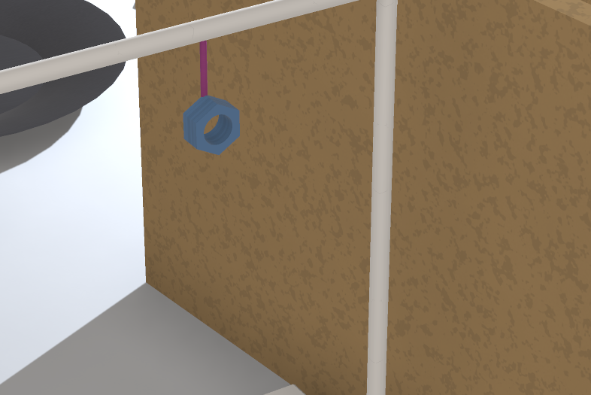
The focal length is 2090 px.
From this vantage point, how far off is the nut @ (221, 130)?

671 mm

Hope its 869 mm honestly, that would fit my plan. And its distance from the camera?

671 mm

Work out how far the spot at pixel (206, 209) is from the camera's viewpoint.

884 mm

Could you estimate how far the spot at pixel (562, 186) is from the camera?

701 mm

